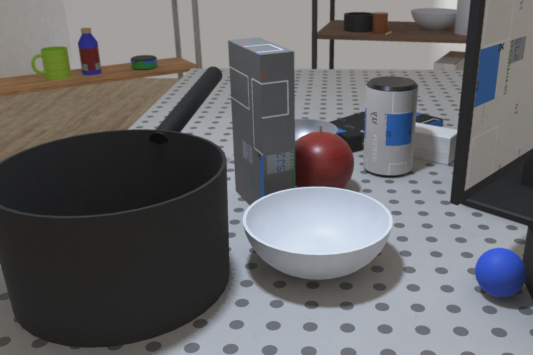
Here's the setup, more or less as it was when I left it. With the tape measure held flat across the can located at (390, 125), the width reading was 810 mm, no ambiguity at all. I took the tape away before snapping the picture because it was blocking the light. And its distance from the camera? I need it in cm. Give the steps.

810 mm can't be right, so I'll go by the picture.
Real span ≈ 6.4 cm
Edges: (365, 125), (414, 128)
Span in pixels = √((414 - 365)² + (128 - 125)²) = 49 px
Focal length ≈ 580 px
Distance = focal length · real span / span in pixels = 580 · 6.4 / 49 = 75.8 cm
